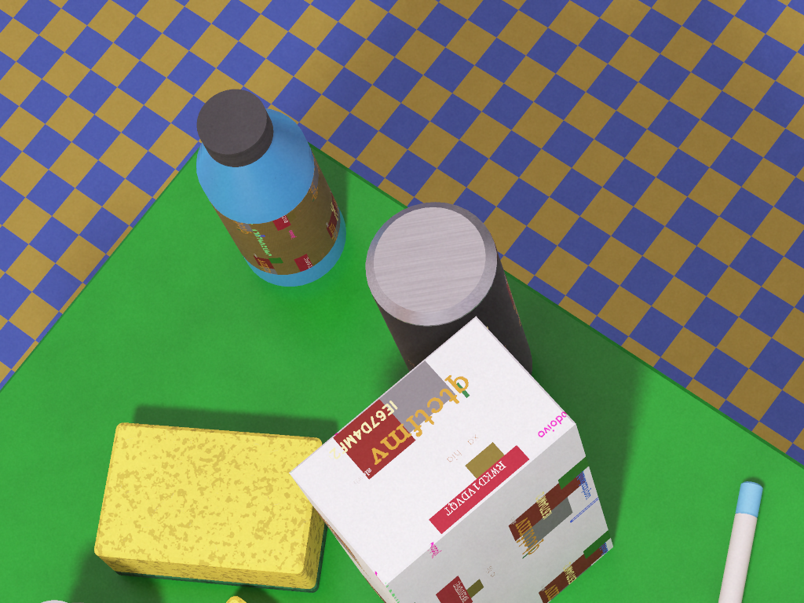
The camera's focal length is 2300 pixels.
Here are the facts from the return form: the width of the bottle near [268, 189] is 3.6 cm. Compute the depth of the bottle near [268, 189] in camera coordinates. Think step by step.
True size: about 3.6 cm, as given
Edge pixels: (217, 211), (316, 161)
Apparent size = sqrt((316 - 217)^2 + (211 - 161)^2) = 111 px
Depth = focal length * true size / apparent size = 2300 * 3.6 / 111 = 74.6 cm
